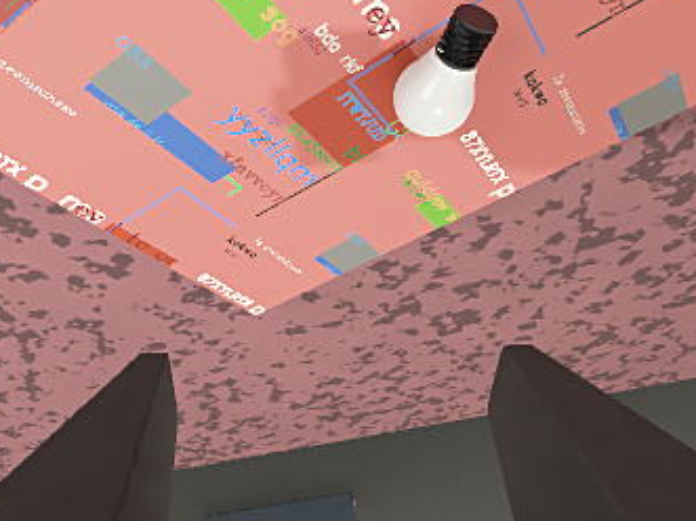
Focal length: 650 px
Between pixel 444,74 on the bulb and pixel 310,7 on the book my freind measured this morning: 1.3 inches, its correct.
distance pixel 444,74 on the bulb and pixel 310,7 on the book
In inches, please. 1.3
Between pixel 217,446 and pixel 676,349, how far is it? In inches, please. 10.4
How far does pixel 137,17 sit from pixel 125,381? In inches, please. 3.3
